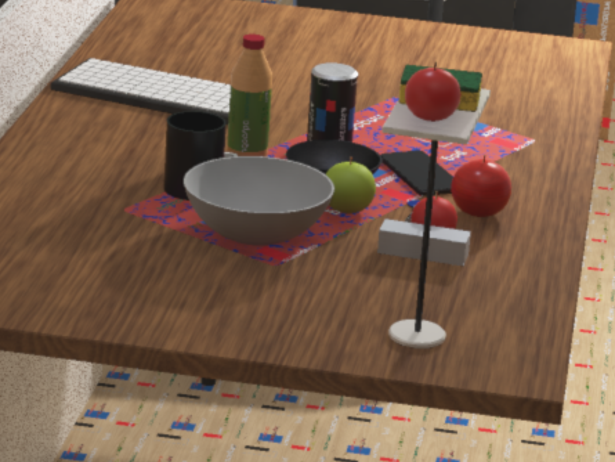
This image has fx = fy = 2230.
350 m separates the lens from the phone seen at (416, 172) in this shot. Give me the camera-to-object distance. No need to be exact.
It looks closer to 3.1 m, so I'd double-check that 350 m.
